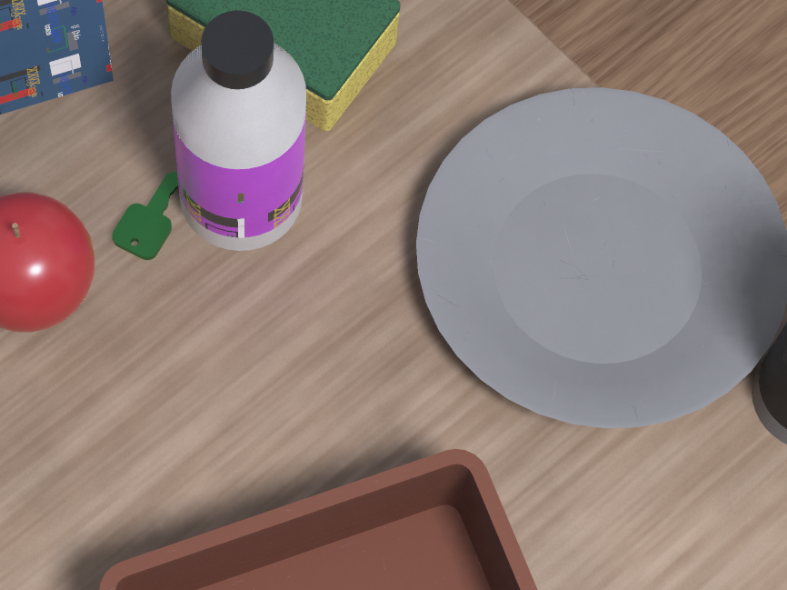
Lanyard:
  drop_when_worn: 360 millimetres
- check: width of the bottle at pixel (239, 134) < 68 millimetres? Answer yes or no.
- Yes.
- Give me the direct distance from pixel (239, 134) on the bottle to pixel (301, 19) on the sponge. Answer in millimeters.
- Straight line: 124 millimetres.
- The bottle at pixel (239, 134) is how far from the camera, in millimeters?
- I'd say 870 millimetres.
